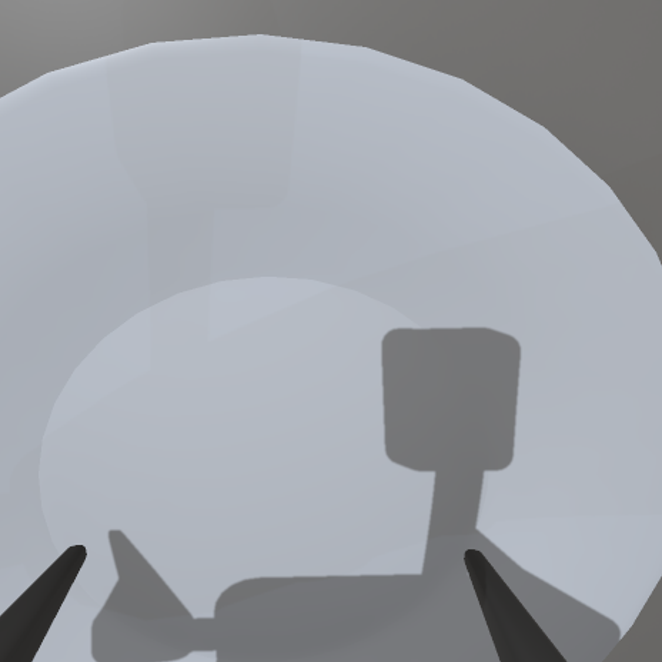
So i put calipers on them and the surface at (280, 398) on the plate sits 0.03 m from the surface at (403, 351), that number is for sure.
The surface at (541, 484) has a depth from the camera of 0.124 m.
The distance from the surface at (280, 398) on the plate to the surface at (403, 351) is 0.03 m.
